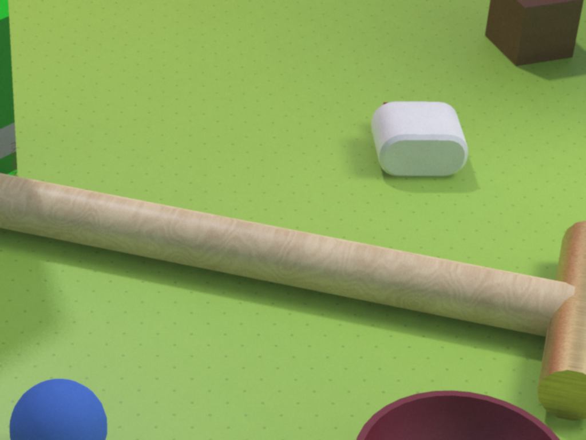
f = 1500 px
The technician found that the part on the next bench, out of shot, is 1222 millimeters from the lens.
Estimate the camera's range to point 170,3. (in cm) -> about 90.2 cm
